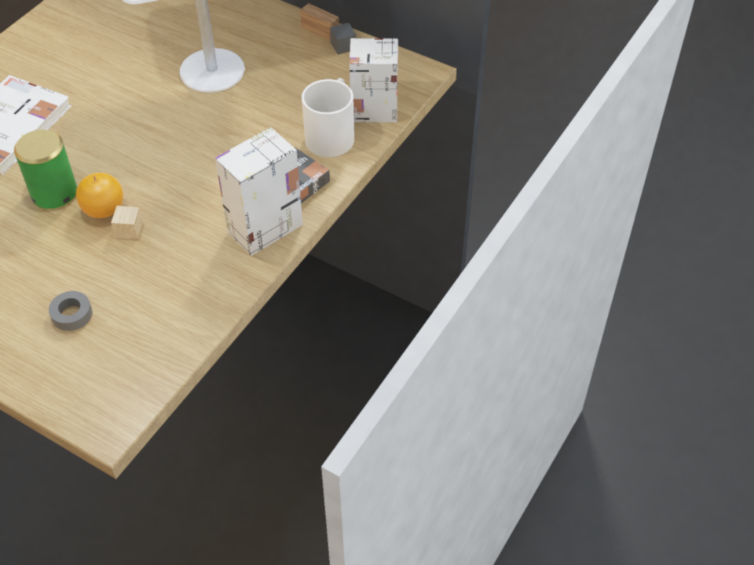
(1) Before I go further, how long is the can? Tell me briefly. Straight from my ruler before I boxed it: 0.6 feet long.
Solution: Based on your figure, 0.6 feet.
